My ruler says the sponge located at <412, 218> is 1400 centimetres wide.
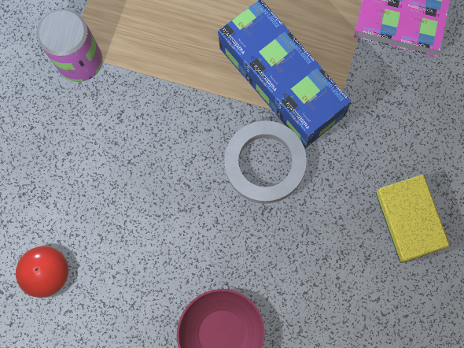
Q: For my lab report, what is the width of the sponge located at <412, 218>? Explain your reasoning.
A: 1400 centimetres can't be right, so I'll go by the picture.
Distance ≈ 115.2 cm
Edge pixels: (388, 226), (437, 209)
Size in the image = √((437 - 388)² + (226 - 209)²) = 52 px
Focal length ≈ 830 px
Real size = distance × size in the image / focal length = 115.2 × 52 / 830 = 7.2 cm
